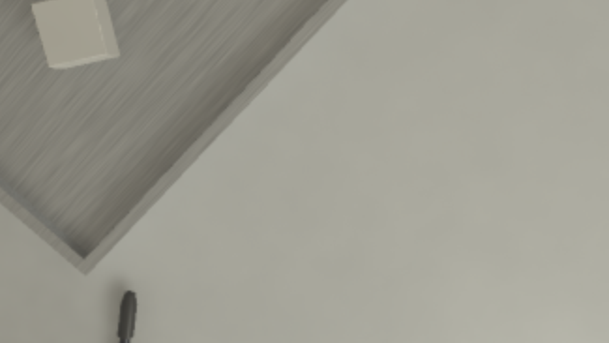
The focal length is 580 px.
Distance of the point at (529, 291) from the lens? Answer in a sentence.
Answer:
Its depth is about 35.8 cm.
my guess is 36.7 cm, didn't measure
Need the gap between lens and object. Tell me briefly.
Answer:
35.8 cm, roughly.
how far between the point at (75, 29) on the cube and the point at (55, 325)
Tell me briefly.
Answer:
Roughly 17.6 cm.
